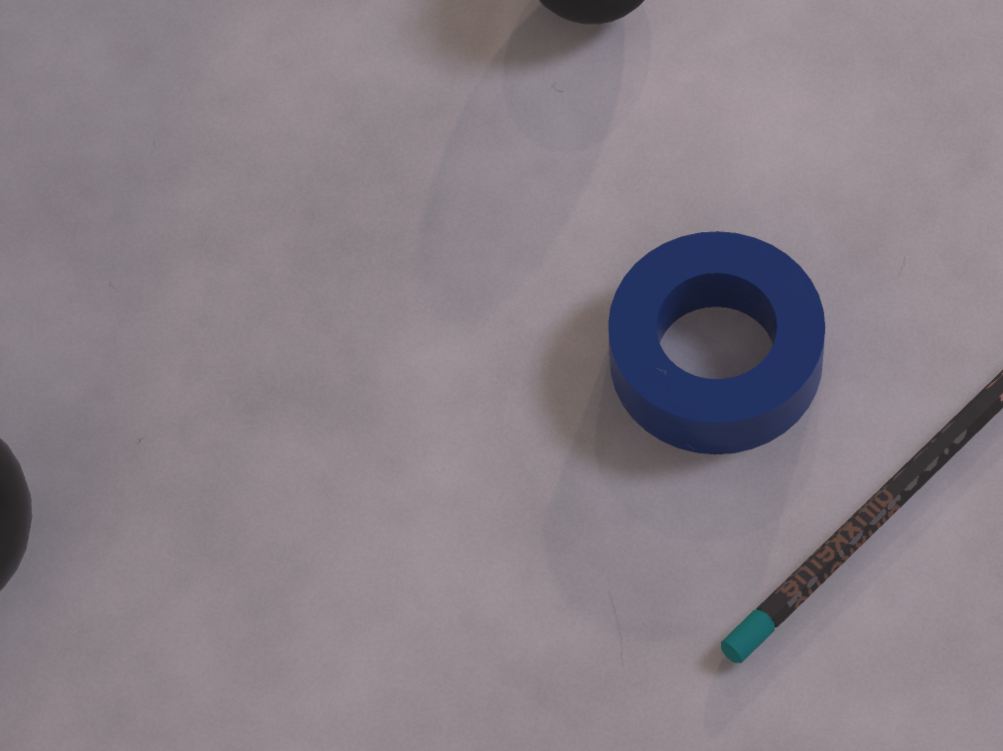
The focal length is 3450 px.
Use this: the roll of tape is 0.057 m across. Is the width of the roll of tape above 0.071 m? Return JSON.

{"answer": false}

